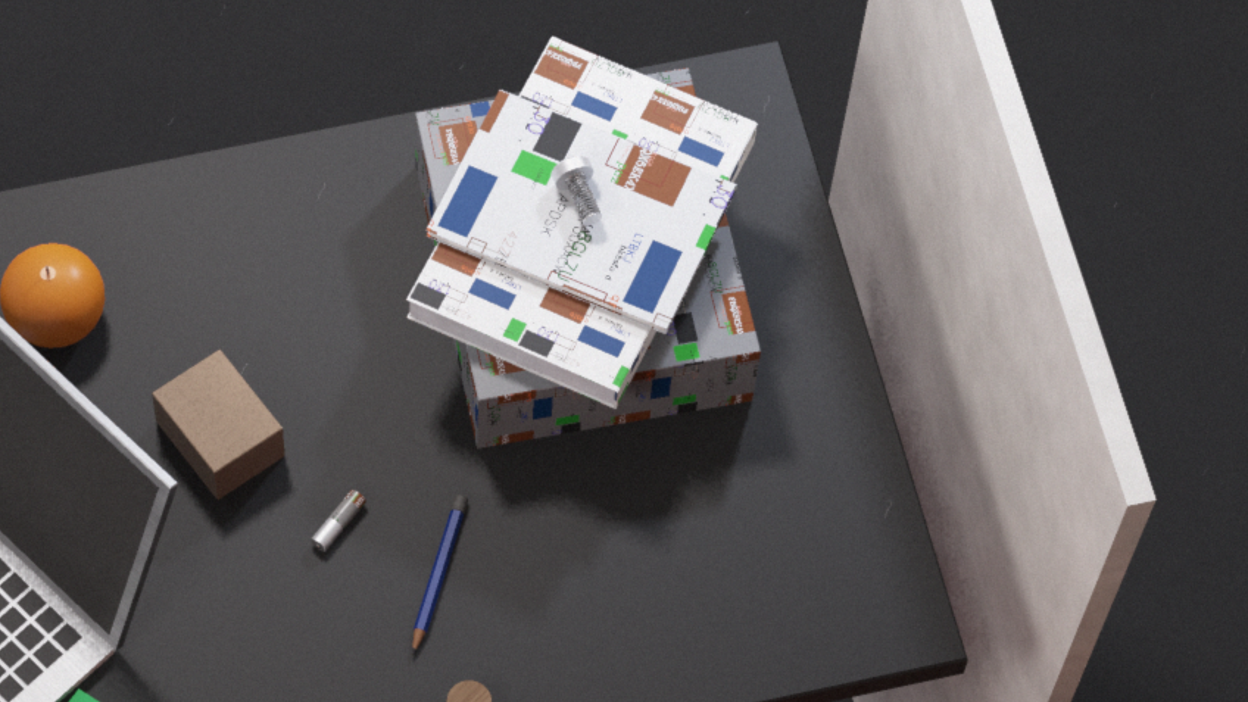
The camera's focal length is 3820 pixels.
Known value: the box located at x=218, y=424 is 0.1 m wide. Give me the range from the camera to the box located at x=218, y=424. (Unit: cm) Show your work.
True size ≈ 10.0 cm (given)
Edge pixels: (181, 376), (257, 473)
Size in the image = √((257 − 181)² + (473 − 376)²) = 123 px
Distance from the camera = focal length × true size / size in the image = 3820 × 10.0 / 123 = 310.6 cm
